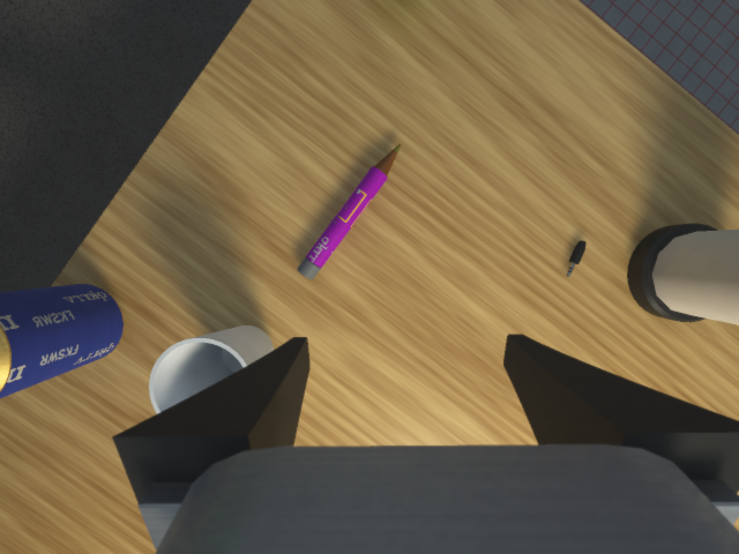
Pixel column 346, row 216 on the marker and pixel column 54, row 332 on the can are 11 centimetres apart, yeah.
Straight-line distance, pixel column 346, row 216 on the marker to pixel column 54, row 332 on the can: 11 centimetres.
